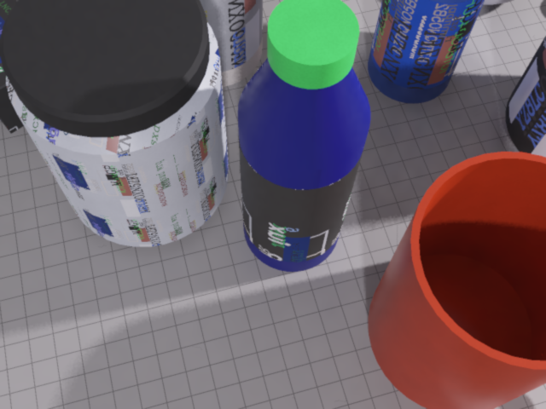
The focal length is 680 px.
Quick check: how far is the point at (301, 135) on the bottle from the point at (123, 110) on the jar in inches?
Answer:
Estimated: 2.6 inches.
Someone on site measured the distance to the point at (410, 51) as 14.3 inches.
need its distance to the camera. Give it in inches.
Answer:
14.3 inches, as you mentioned.
